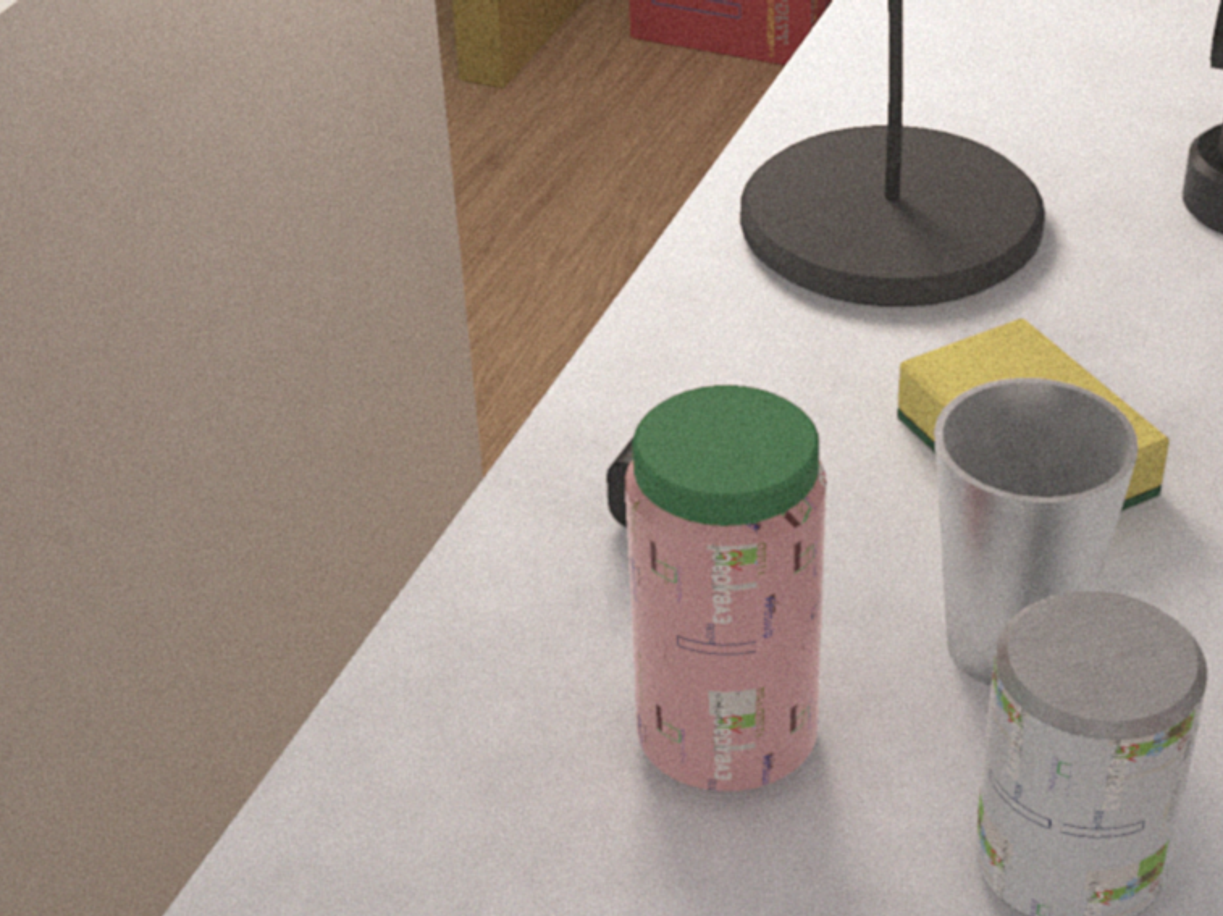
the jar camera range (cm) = 77.3
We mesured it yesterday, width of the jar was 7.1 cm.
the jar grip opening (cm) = 7.1
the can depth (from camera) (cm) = 73
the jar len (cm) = 16.1
